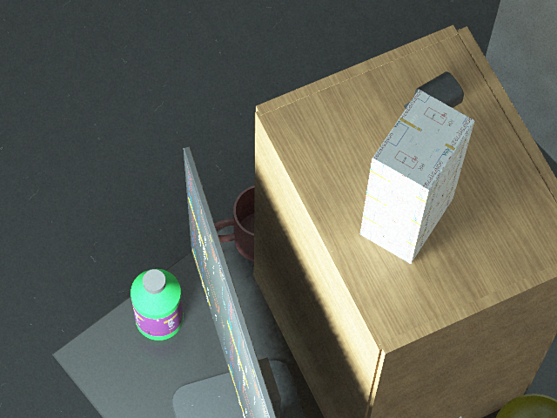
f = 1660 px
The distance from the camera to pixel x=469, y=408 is 2.2 m.
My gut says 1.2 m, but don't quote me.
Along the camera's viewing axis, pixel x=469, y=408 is 2.2 m out.
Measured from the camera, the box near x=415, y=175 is 1.6 m away.
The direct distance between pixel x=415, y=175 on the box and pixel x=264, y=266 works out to 0.6 m.
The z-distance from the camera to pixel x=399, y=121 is 1.7 m.
